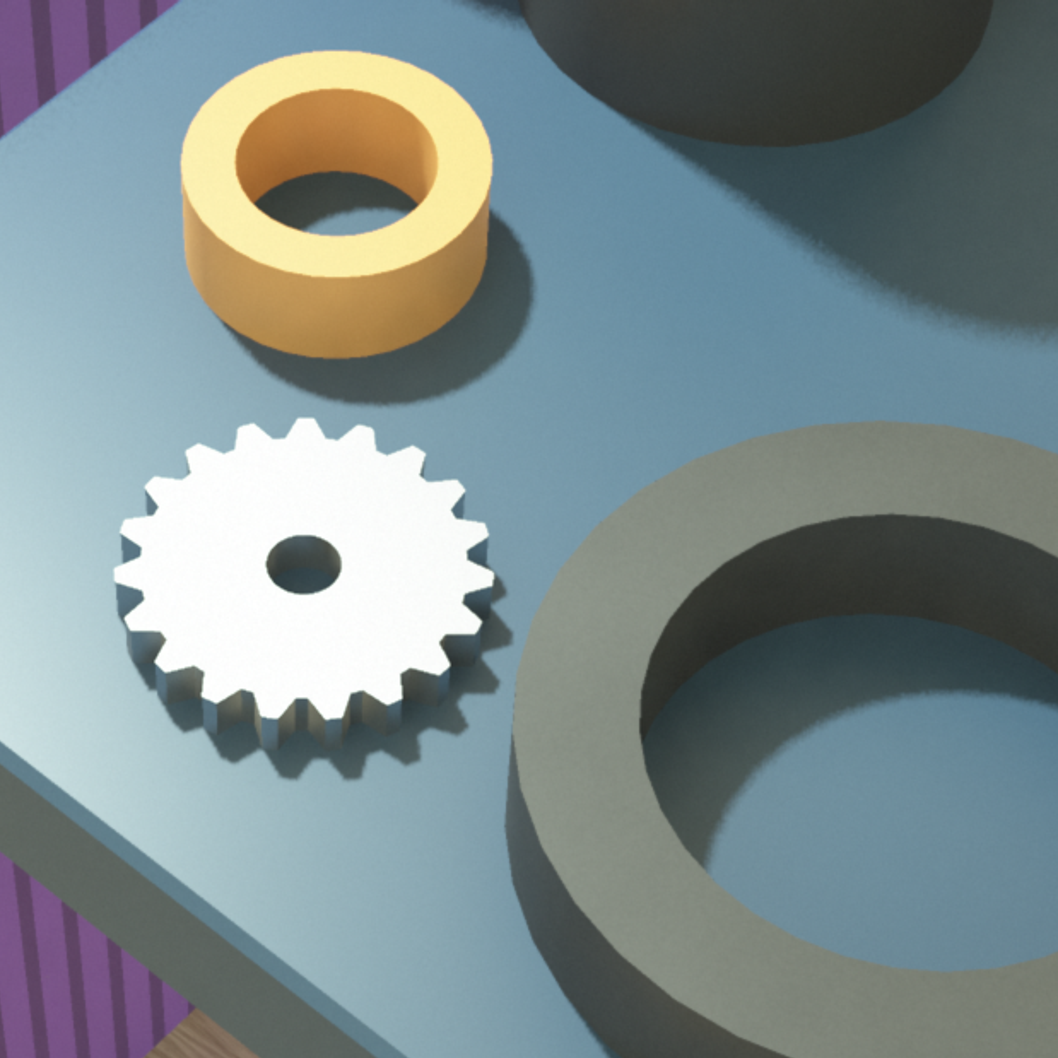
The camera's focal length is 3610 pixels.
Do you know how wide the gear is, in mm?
55 millimetres.
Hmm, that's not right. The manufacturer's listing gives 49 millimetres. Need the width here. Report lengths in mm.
49 millimetres.
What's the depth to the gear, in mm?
465 millimetres.
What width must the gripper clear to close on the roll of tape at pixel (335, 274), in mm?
42 millimetres.
